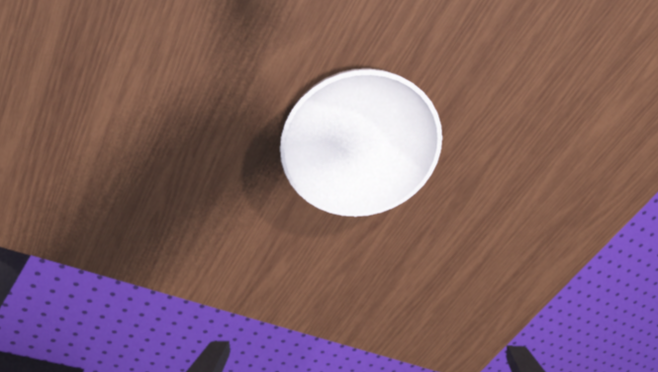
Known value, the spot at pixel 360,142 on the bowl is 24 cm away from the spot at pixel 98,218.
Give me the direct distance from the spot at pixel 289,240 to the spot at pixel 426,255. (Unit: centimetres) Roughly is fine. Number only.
14
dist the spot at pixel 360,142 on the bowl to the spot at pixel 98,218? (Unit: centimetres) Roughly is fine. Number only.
24
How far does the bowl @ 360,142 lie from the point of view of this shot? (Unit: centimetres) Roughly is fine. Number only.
45
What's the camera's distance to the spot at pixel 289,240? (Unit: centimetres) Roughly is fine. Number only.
50
